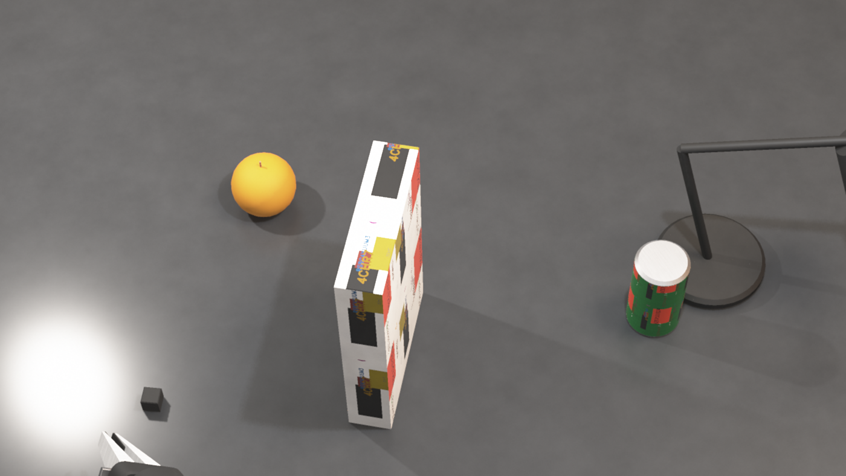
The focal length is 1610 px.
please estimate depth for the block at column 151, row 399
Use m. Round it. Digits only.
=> 1.9
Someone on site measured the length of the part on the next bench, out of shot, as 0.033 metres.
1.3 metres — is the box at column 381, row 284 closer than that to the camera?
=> No.
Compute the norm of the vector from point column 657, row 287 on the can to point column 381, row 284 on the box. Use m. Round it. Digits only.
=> 0.4
